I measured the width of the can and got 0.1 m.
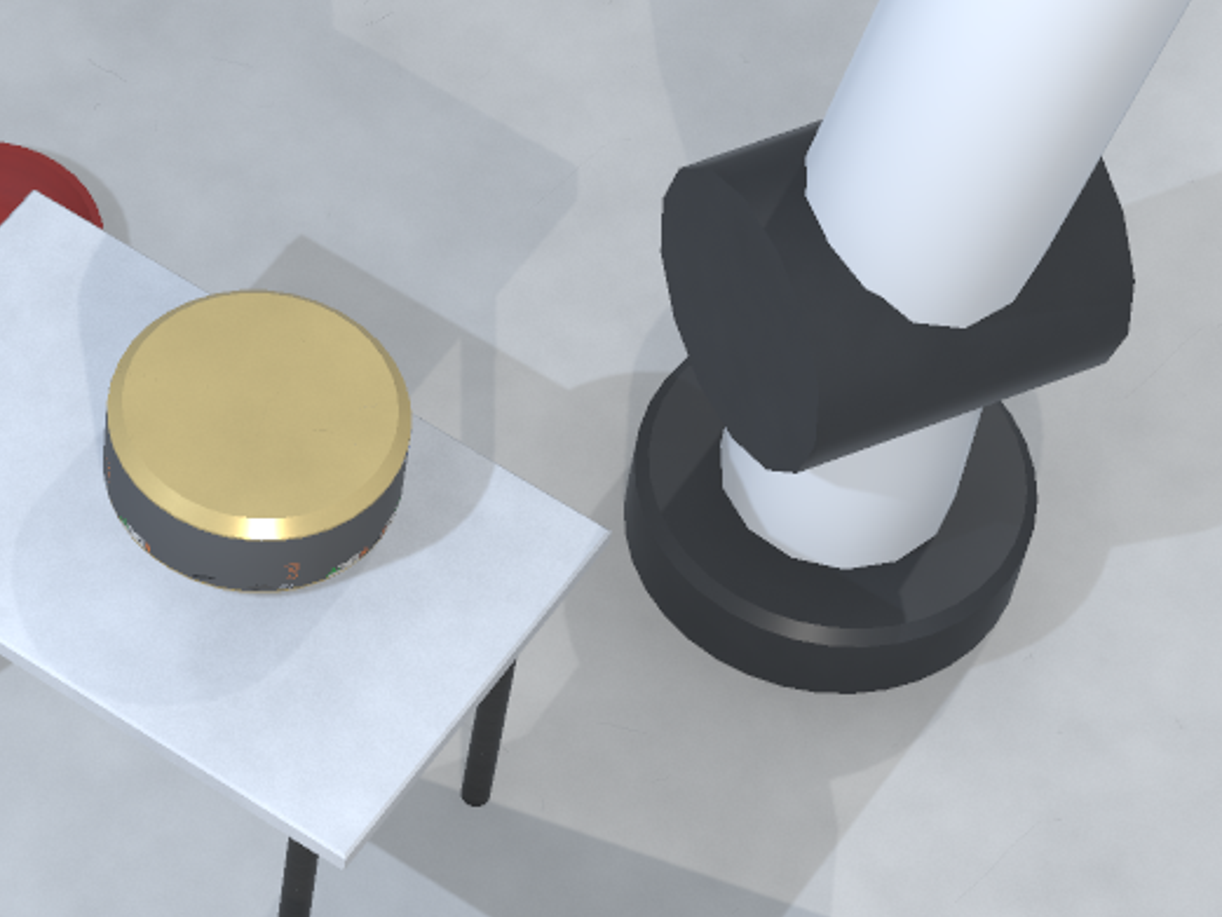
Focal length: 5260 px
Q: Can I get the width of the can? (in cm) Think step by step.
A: Actual size ≈ 10.0 cm (from the question)
There's nothing to calculate: the width is 10.0 cm.
